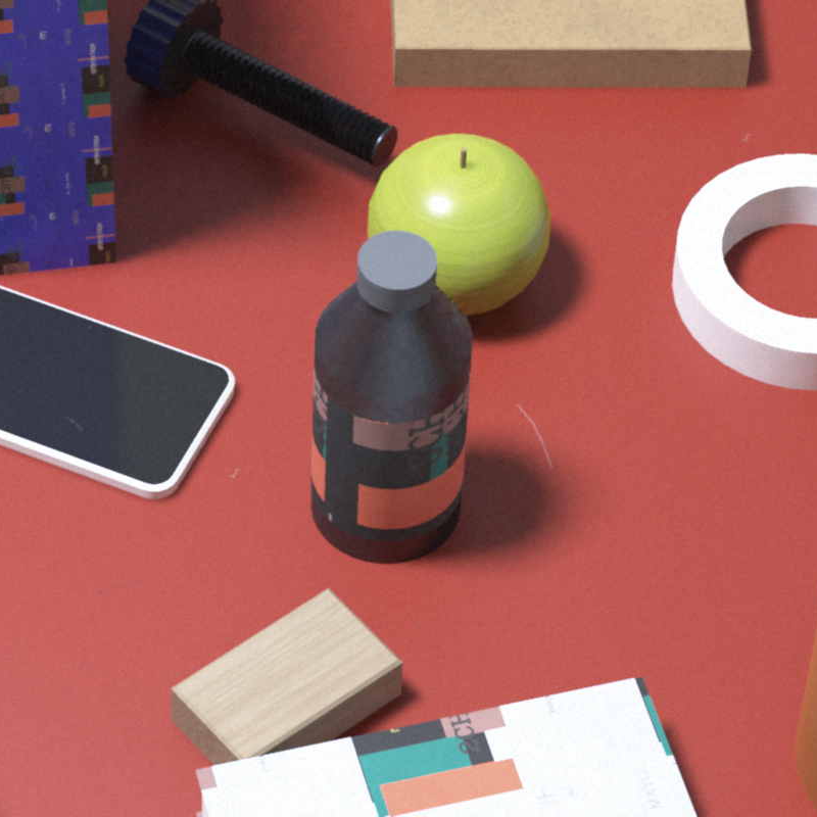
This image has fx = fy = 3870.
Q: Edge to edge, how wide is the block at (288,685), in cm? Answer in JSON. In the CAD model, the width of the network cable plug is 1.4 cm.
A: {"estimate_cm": 5}
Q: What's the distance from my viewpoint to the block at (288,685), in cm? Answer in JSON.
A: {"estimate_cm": 148}
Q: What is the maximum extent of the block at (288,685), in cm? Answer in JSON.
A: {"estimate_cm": 8}
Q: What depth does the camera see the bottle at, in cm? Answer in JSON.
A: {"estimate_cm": 148}
